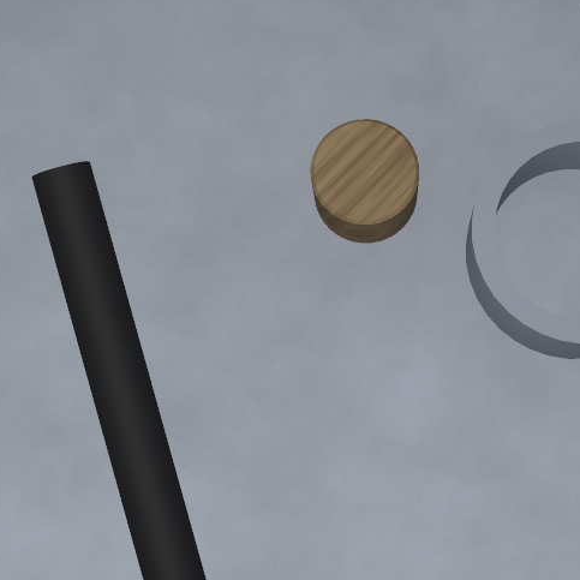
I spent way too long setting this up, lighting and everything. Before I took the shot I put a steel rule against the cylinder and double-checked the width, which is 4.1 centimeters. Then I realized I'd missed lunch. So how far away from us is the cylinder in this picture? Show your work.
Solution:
Actual span = 4.1 cm (your figure)
Edges: (311, 181), (418, 181)
Apparent span = 418 - 311 = 107 px
Focal length ≈ 1620 px
Depth = focal length · actual span / apparent span = 1620 · 4.1 / 107 = 62.1 cm
